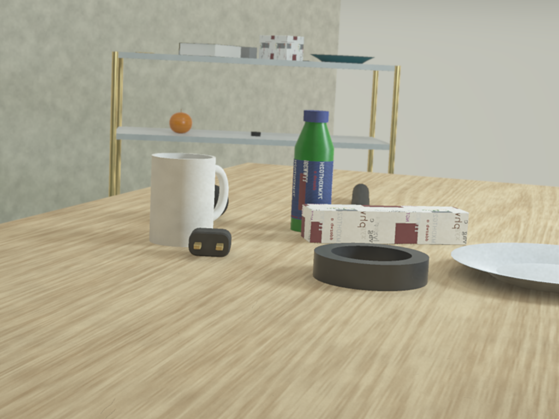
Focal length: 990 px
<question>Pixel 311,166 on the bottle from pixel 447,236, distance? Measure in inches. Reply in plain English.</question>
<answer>Approximately 6.9 inches.</answer>
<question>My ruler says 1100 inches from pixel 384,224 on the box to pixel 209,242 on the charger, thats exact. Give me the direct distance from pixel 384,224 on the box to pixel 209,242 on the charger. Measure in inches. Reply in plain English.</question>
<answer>It looks closer to 8.8 inches, so I'd double-check that 1100 inches.</answer>
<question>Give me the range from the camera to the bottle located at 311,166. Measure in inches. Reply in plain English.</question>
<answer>Somewhere near 45.3 inches.</answer>
